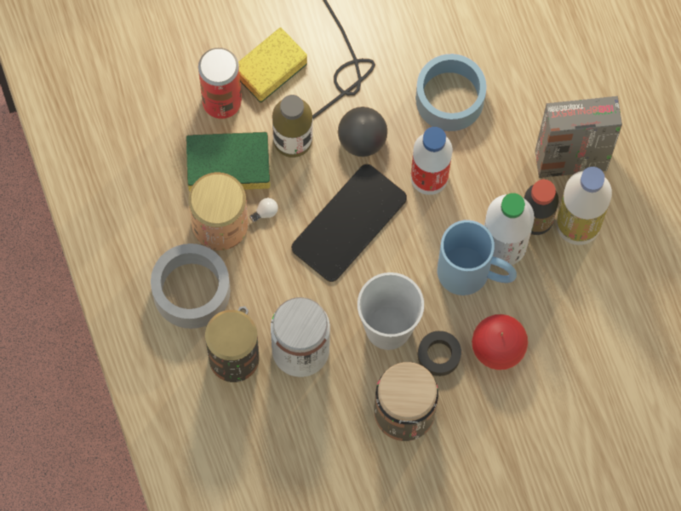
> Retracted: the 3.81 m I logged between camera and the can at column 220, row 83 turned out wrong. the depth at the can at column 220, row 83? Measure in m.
I'd say 3.35 m.
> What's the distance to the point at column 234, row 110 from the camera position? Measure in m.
The point at column 234, row 110 sits about 3.46 m away.
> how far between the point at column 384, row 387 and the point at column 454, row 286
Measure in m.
0.2 m or so.
